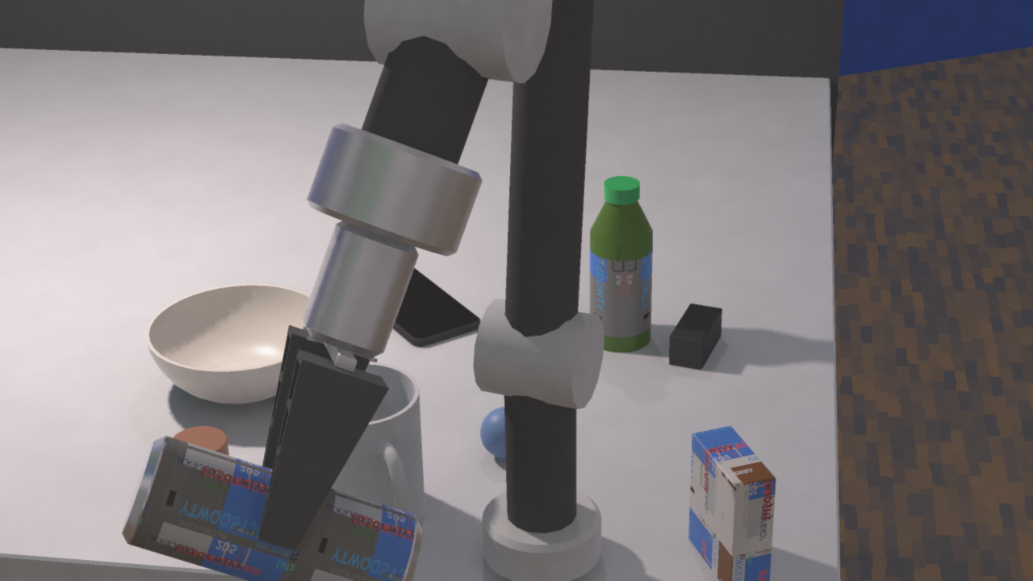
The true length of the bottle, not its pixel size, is 15.3 centimeters.
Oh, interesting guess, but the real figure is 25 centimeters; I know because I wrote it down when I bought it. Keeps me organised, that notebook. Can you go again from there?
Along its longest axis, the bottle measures 25 centimeters.
